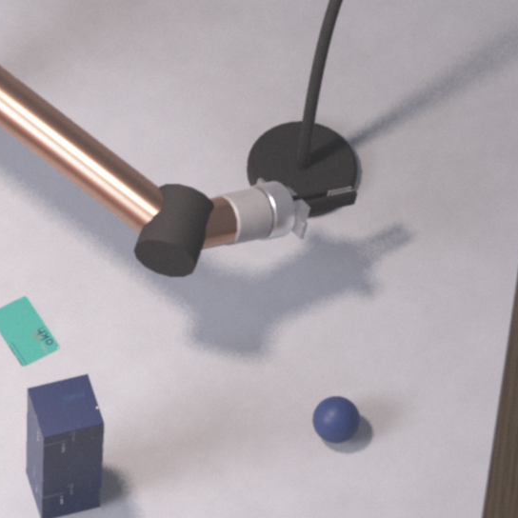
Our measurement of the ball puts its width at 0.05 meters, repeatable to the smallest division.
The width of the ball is 0.05 meters.
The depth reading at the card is 4.77 meters.
